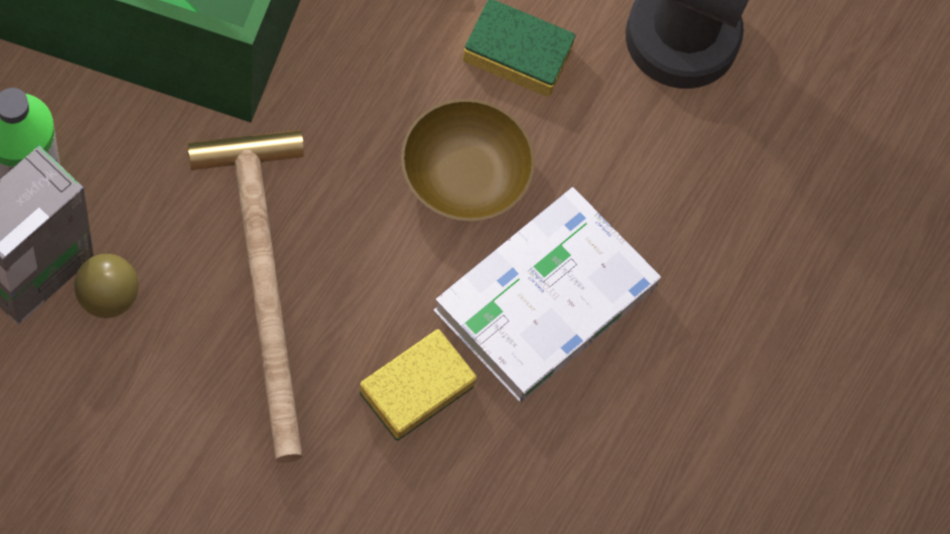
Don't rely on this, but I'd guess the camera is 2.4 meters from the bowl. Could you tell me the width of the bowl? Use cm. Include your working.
Distance from the camera ≈ 233.8 cm
Endpoints: (401, 159), (534, 159)
Apparent span = 534 − 401 = 133 px
Focal length ≈ 2420 px
Physical span = distance from the camera × apparent span ÷ focal length = 233.8 × 133 ÷ 2420 = 12.8 cm
